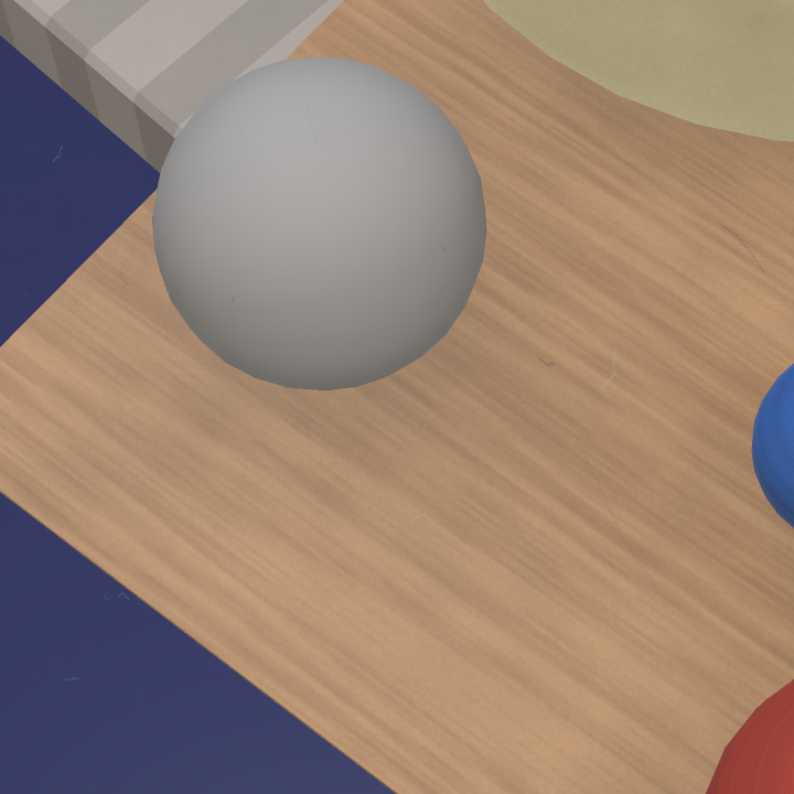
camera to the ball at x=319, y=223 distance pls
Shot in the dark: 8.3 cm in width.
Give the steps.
Physical size ≈ 6.5 cm
Edges: (155, 244), (483, 203)
Size in pixels = √((483 − 155)² + (244 − 203)²) = 331 px
Focal length ≈ 3070 px
Distance from the camera = focal length × physical size ÷ size in pixels = 3070 × 6.5 ÷ 331 = 60.3 cm
